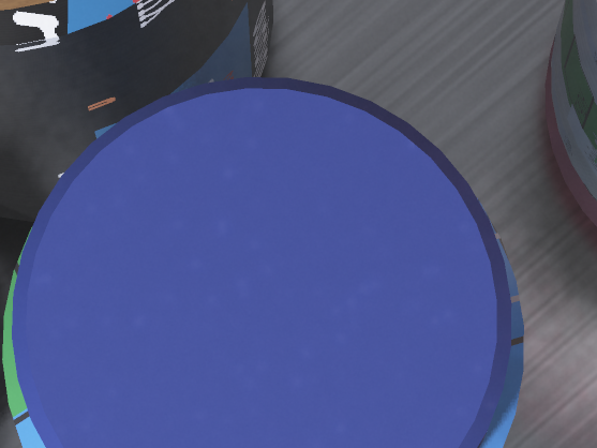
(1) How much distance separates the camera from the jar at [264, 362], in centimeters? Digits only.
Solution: 41.9
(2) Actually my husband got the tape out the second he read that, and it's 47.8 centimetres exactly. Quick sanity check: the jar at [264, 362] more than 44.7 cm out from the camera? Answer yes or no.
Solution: yes
